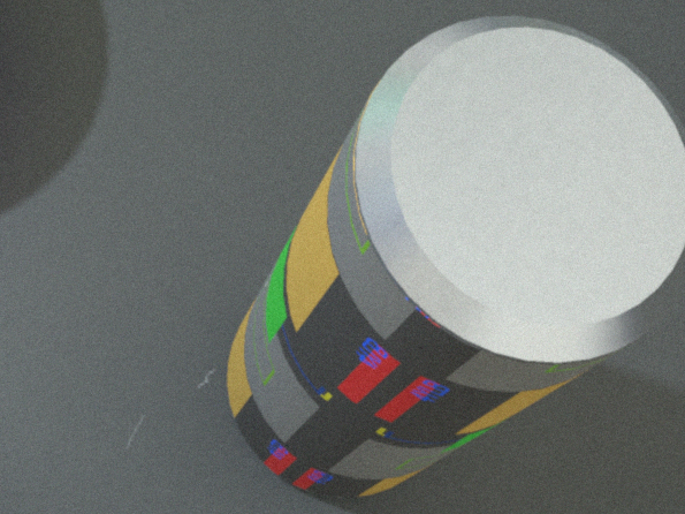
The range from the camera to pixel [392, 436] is 9.2 inches.
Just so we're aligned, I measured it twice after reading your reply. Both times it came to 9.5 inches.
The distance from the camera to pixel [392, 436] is 9.5 inches.
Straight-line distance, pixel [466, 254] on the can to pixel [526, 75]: 1.2 inches.
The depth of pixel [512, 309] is 7.2 inches.
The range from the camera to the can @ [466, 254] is 7.3 inches.
